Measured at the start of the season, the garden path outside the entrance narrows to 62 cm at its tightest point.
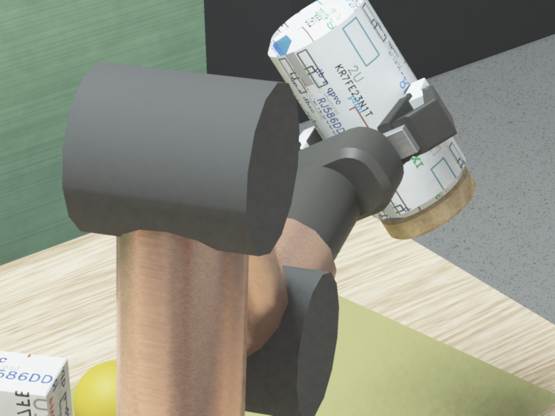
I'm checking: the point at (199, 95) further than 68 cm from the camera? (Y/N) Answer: Y.
